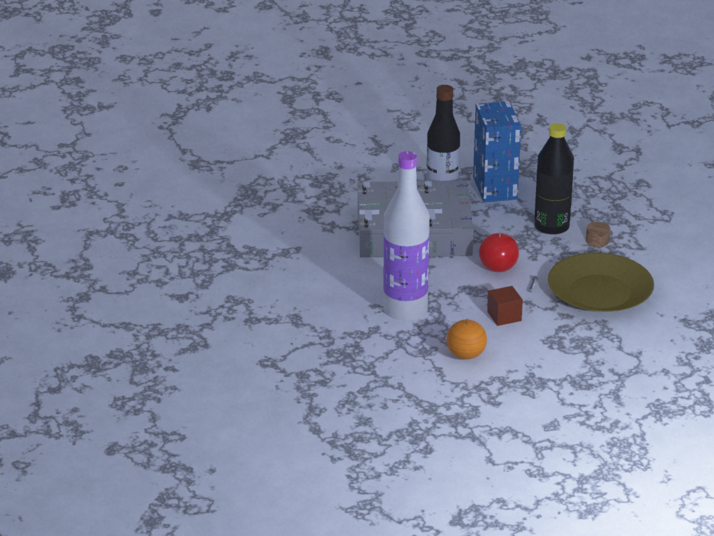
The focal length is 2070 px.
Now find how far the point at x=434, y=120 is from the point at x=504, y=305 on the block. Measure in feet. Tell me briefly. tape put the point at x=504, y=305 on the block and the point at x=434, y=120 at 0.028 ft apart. Roughly 1.4 ft. The 0.028 ft figure must have the wrong number or unit.
